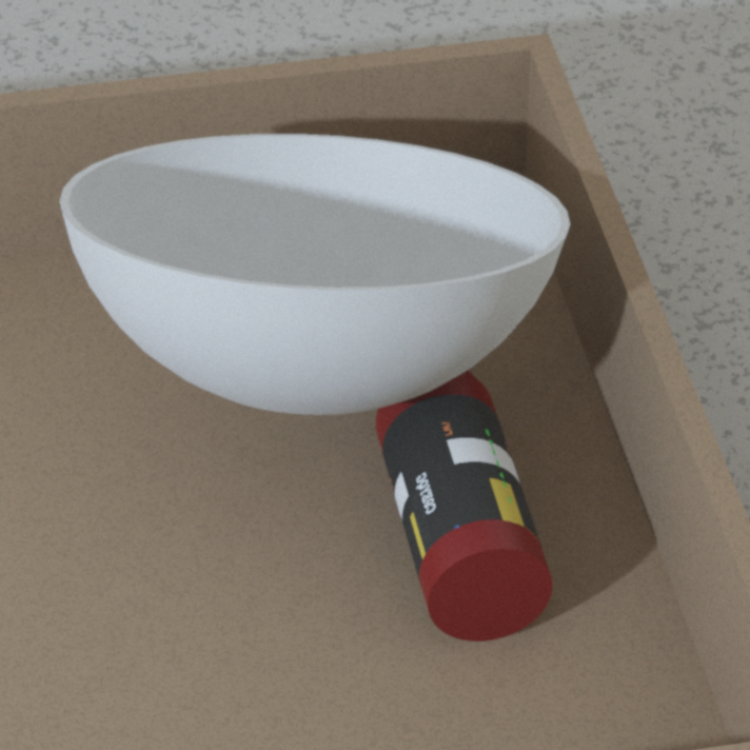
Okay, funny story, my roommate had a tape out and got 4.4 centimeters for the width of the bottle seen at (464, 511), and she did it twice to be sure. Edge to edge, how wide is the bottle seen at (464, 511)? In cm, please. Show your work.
Physical size = 4.4 cm (your figure)
There's nothing to calculate: the width is 4.4 cm.
